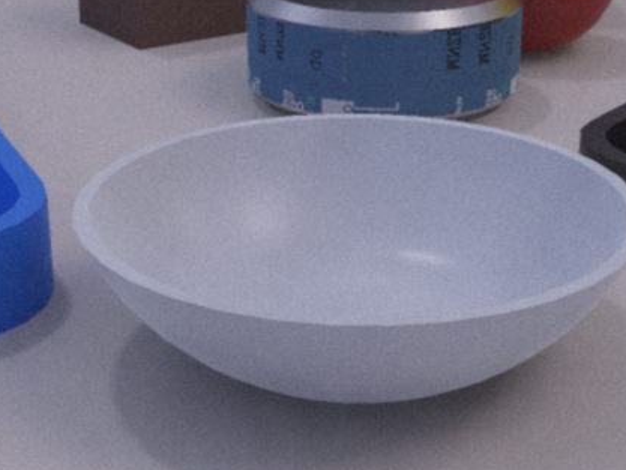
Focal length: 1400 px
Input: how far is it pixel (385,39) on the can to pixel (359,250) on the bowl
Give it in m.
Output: 0.101 metres
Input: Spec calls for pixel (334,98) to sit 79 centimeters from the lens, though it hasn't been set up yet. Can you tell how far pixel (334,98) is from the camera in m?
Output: 0.403 metres
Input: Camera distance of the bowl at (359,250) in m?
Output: 0.312 metres
